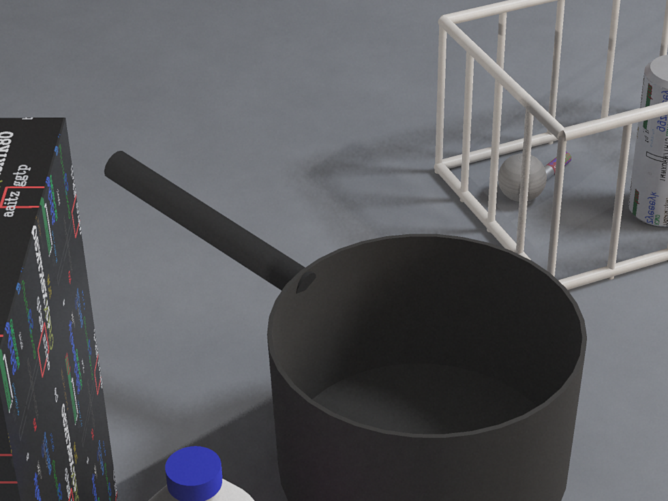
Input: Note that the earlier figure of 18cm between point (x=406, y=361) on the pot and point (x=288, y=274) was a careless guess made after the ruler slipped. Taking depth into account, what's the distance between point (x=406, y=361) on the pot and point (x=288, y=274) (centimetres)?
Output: 13.9 cm
